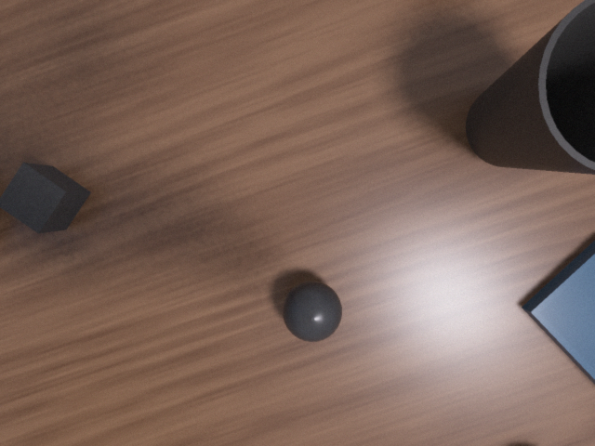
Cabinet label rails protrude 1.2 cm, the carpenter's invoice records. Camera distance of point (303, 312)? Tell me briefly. Point (303, 312) has a depth from the camera of 26.8 cm.
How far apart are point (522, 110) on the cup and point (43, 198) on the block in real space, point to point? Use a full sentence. The direct distance between point (522, 110) on the cup and point (43, 198) on the block works out to 27.7 cm.
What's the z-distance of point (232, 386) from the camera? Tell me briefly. Point (232, 386) sits 31.1 cm from the camera.
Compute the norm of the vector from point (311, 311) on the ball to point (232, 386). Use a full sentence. The Euclidean distance from point (311, 311) on the ball to point (232, 386) measures 9.4 cm.
